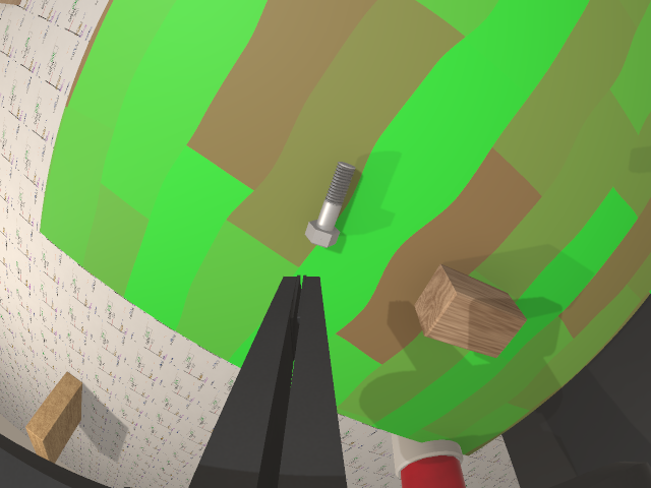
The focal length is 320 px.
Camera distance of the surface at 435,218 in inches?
Around 8.5 inches
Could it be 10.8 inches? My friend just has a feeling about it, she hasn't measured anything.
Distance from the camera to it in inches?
Around 8.5 inches
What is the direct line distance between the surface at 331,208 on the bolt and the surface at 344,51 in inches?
Around 3.9 inches
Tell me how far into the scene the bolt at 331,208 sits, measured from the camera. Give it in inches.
Around 7.9 inches
